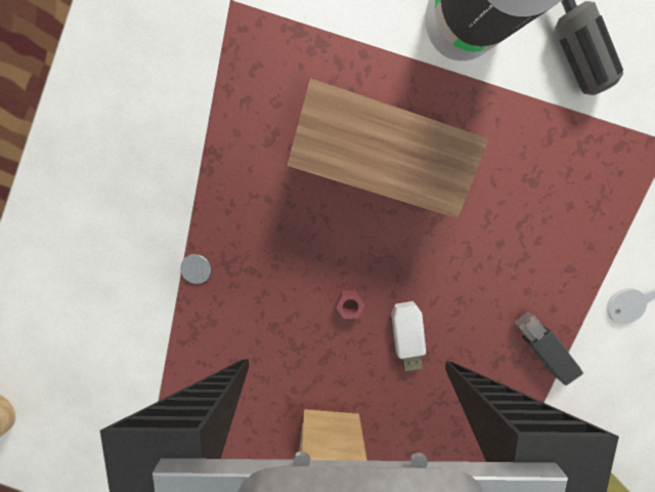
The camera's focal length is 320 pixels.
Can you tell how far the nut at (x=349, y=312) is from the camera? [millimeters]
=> About 211 millimeters.
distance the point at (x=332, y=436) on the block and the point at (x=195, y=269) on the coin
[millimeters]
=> Estimated: 140 millimeters.
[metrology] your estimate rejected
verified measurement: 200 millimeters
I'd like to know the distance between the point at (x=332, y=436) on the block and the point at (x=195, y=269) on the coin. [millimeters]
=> It comes to 200 millimeters.
